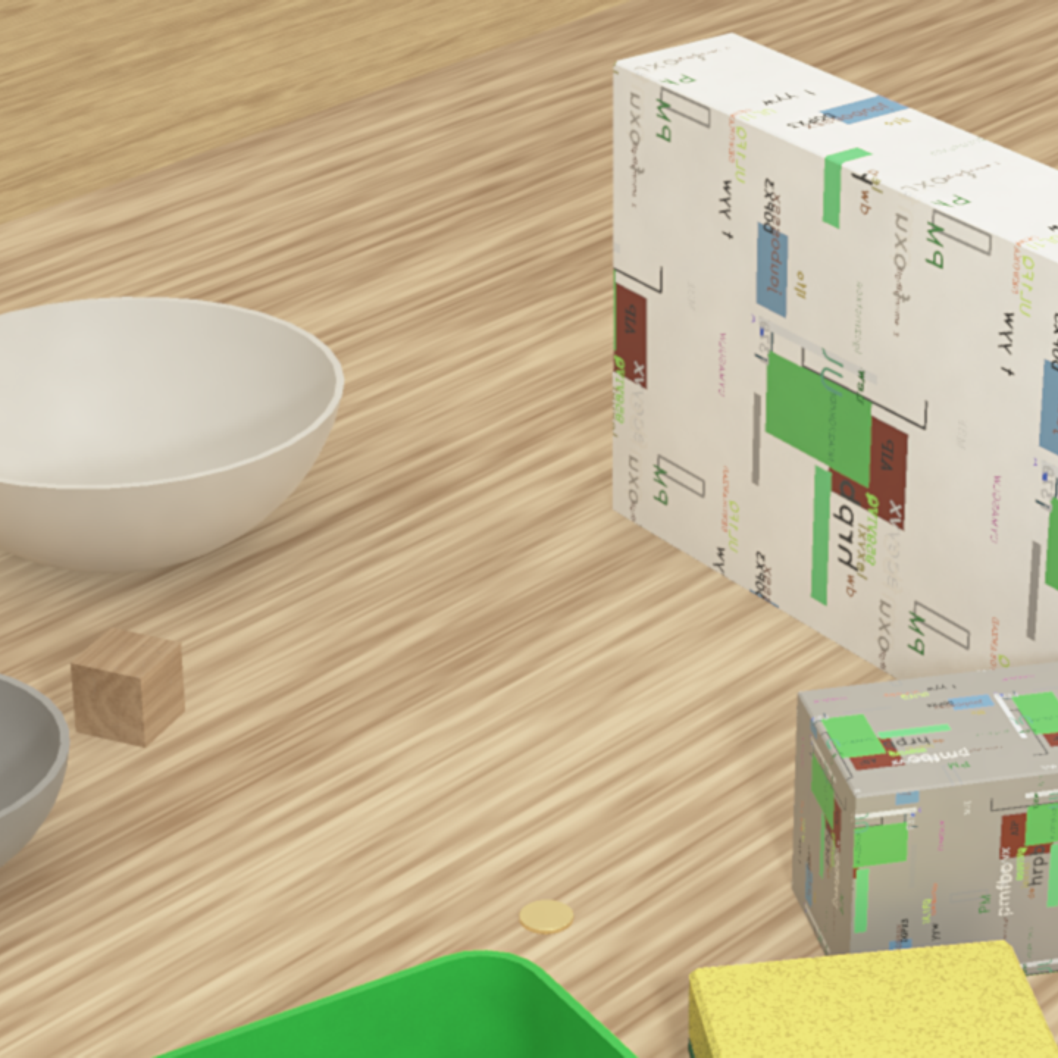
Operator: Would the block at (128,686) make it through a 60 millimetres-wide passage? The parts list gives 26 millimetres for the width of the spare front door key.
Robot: yep
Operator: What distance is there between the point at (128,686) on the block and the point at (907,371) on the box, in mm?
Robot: 302 millimetres
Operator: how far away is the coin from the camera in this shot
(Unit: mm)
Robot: 1146 millimetres
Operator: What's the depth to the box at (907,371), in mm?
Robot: 1242 millimetres
